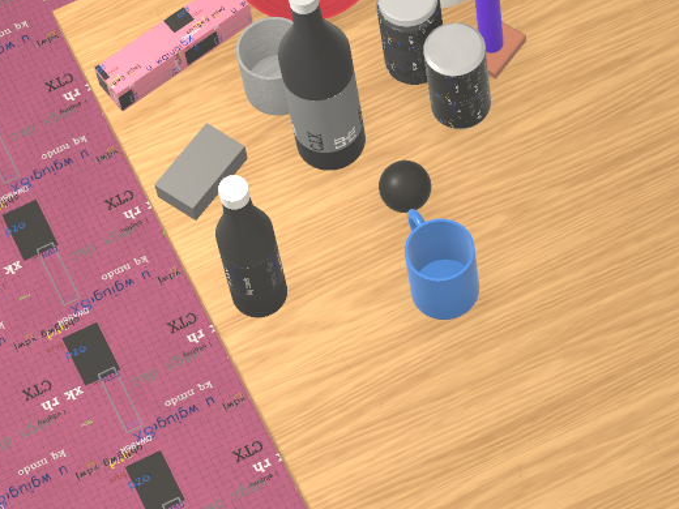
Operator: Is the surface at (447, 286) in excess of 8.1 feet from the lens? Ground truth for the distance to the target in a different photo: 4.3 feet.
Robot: yes
